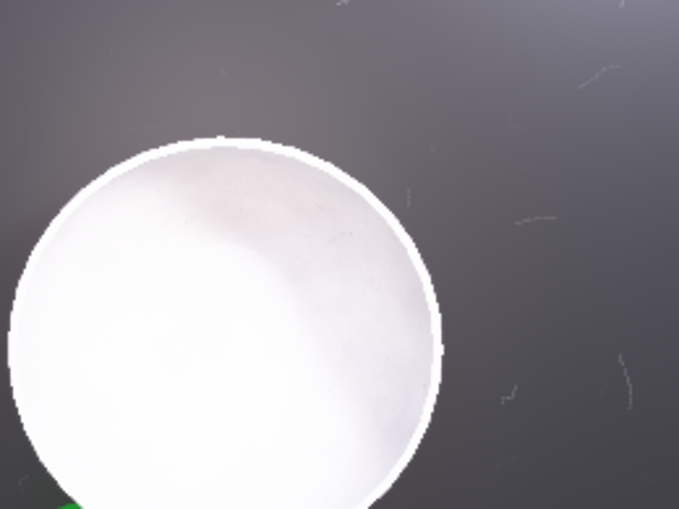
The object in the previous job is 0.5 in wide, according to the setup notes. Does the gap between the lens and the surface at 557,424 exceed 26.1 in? Nope.
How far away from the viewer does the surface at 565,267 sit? 18.3 in.
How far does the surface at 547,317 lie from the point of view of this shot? 18.4 in.
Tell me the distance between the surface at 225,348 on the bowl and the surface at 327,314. 1.8 in.
